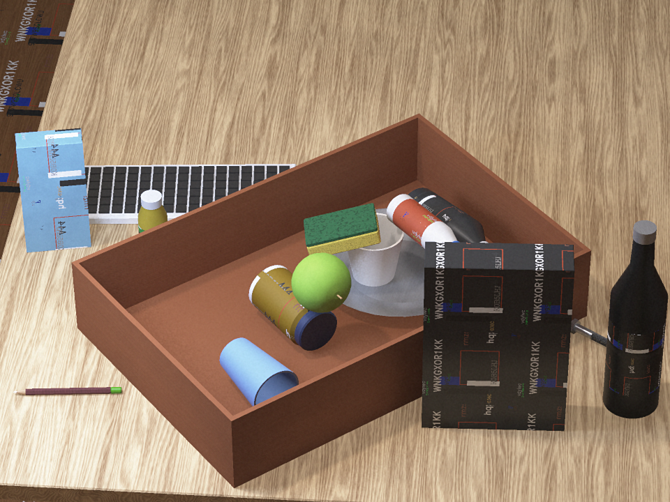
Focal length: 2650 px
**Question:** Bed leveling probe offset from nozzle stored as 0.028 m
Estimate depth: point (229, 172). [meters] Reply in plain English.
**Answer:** The camera sees point (229, 172) at a depth of 4 m.

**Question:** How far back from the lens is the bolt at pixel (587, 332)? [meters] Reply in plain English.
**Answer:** The camera is separated from the bolt at pixel (587, 332) by 3.71 m.

